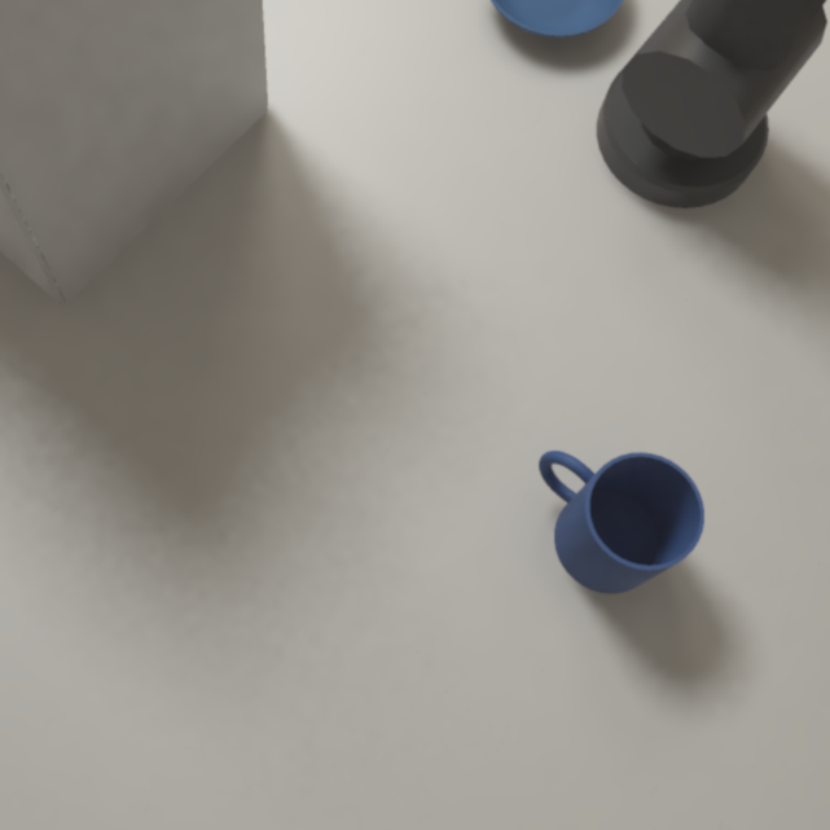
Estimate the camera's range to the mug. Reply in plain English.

About 94.1 centimetres from the camera.

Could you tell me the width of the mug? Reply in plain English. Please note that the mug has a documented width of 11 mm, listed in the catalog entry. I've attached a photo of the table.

Roughly 11 centimetres. The 11 mm figure must have the wrong number or unit.

